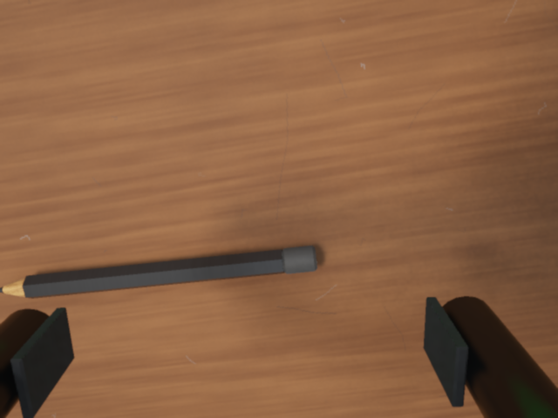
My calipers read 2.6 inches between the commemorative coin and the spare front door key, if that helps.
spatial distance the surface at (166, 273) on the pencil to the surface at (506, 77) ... 5.9 inches
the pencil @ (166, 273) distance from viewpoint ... 7.9 inches
